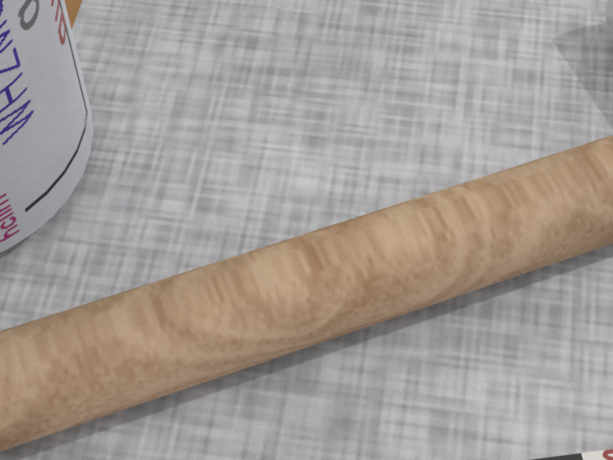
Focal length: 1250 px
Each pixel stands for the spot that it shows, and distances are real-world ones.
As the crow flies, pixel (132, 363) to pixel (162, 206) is 6.2 centimetres.
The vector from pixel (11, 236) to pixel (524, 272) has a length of 12.3 centimetres.
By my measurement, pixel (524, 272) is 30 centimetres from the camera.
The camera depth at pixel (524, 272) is 30 centimetres.
